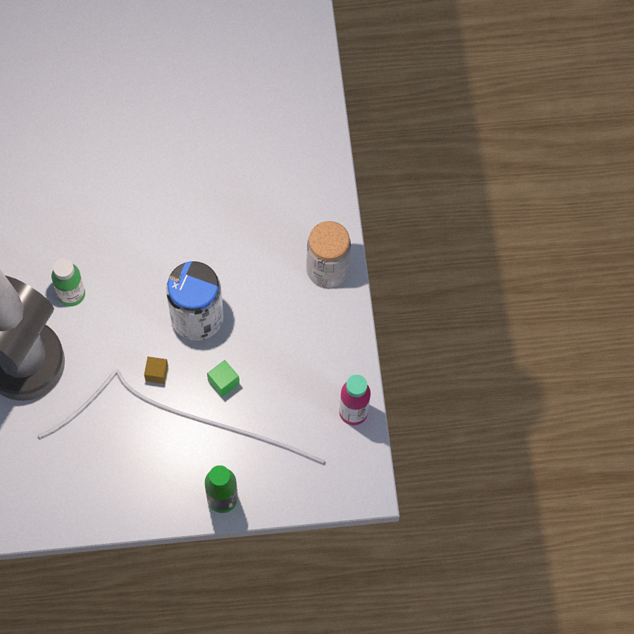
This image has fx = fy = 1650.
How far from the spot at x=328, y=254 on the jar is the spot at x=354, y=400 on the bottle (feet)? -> about 0.7 feet
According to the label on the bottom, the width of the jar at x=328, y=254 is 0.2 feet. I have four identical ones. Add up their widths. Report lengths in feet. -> 0.8 feet
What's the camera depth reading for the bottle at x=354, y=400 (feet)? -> about 7.4 feet
